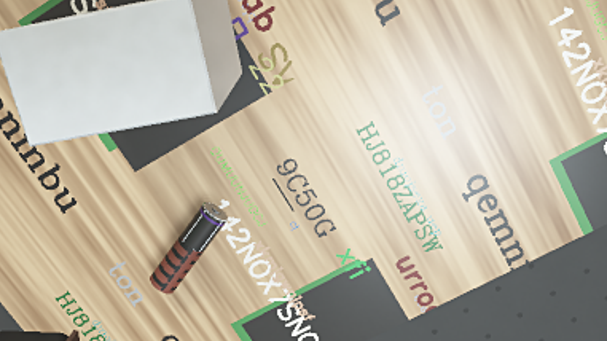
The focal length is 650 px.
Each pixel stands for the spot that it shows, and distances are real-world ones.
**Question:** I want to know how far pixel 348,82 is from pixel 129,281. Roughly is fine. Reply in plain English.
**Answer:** It comes to 15 cm.

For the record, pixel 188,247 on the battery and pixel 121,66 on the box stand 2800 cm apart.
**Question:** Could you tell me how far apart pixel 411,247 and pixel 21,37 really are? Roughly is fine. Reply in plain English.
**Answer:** Estimated: 20 cm.

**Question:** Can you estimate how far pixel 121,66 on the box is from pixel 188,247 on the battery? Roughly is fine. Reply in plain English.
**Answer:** About 12 cm, going by the photo. Is 2800 cm a typo?

